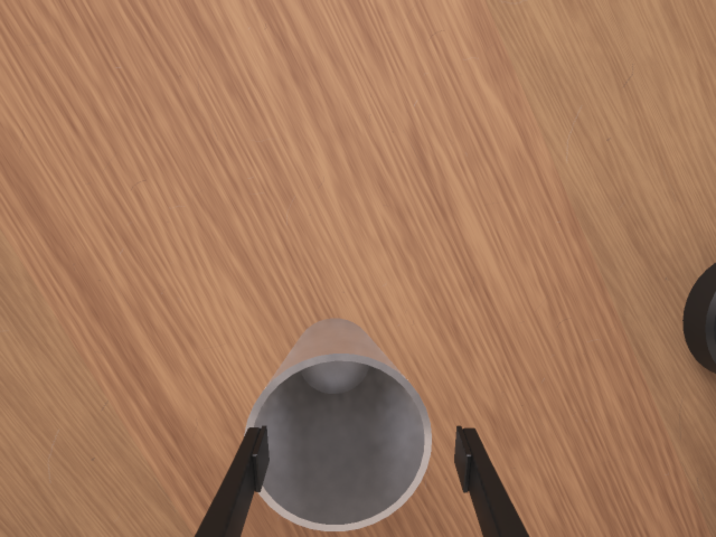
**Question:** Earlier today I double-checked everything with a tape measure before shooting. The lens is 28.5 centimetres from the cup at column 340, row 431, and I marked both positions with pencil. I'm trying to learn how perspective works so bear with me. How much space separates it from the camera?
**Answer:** 28.5 centimetres

